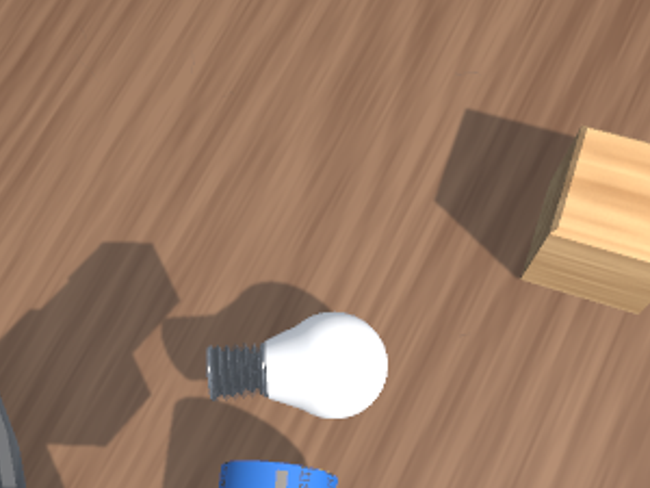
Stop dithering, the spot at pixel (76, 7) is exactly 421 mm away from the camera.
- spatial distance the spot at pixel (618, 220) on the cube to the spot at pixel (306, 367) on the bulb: 126 mm
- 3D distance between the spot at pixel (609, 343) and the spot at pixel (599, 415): 31 mm
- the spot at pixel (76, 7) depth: 421 mm
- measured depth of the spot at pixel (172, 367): 344 mm
